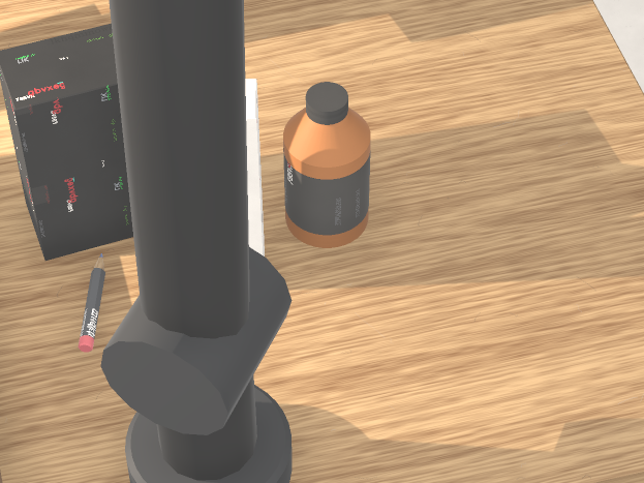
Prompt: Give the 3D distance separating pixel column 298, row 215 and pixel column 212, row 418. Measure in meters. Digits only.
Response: 0.282

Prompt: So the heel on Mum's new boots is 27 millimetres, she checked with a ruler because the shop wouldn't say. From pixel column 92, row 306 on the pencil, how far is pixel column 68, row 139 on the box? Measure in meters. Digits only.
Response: 0.126

